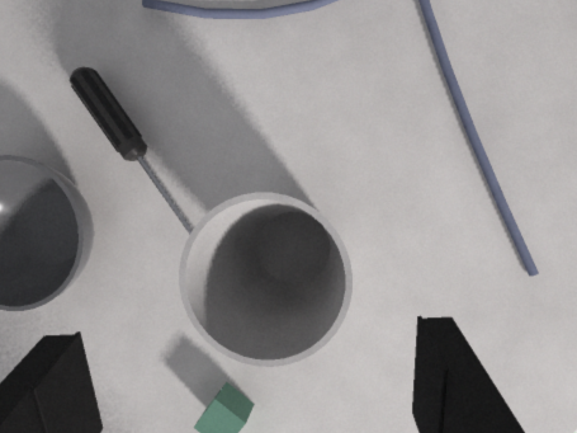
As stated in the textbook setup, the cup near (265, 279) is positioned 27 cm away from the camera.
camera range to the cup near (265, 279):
27 cm
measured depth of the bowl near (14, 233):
30 cm
